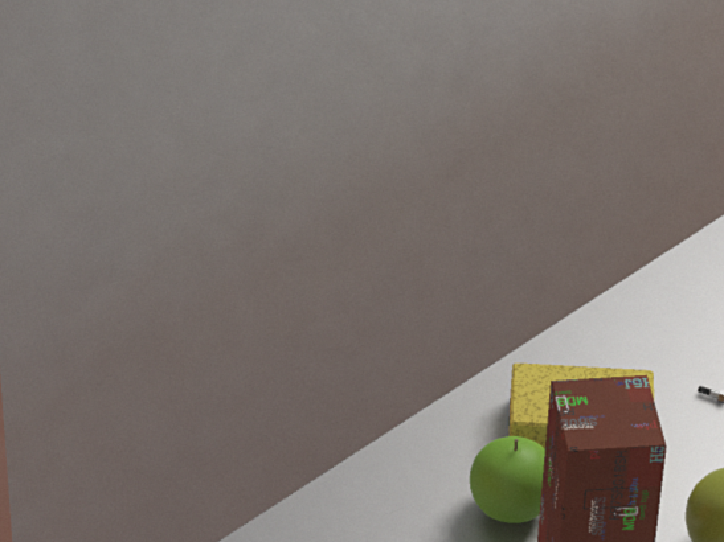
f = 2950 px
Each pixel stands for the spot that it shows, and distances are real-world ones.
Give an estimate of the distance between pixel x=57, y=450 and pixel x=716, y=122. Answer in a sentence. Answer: The segment joining pixel x=57, y=450 and pixel x=716, y=122 has a length of 0.81m.
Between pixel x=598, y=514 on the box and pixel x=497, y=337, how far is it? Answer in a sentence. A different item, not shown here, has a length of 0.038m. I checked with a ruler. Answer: The segment joining pixel x=598, y=514 on the box and pixel x=497, y=337 has a length of 0.71m.
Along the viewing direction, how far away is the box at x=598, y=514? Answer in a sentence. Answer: The distance from the camera to the box at x=598, y=514 is 2m.
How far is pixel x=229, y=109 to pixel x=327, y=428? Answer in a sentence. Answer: The Euclidean distance from pixel x=229, y=109 to pixel x=327, y=428 measures 0.42m.
